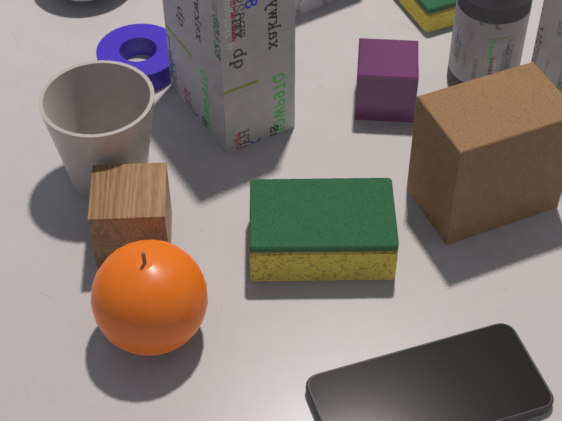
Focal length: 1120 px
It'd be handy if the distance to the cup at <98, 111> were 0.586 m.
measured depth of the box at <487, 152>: 0.761 m.
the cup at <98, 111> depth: 0.867 m.
